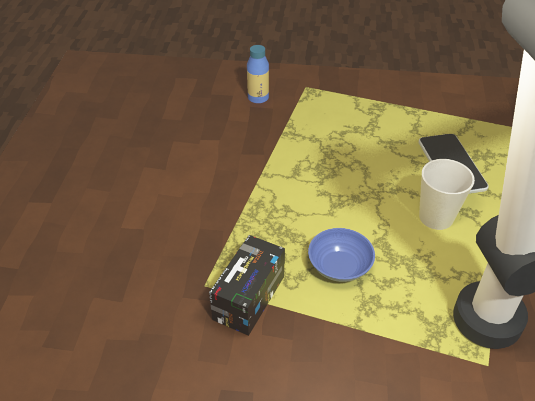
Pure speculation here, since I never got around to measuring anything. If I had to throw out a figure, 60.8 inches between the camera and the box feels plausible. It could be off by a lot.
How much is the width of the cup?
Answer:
2.9 inches
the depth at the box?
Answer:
33.9 inches
